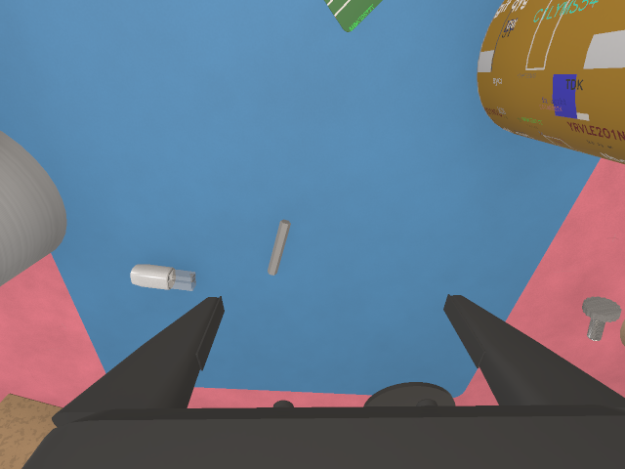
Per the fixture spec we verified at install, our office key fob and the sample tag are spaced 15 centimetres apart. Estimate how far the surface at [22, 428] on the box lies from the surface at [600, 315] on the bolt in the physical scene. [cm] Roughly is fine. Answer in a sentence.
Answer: It comes to 48 centimetres.
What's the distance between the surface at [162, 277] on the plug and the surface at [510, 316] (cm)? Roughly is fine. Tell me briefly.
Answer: roughly 26 centimetres
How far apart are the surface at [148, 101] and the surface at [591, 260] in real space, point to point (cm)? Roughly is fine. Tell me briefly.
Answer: approx 29 centimetres
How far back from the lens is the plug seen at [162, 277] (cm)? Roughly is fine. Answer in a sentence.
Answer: The plug seen at [162, 277] sits about 18 centimetres away.
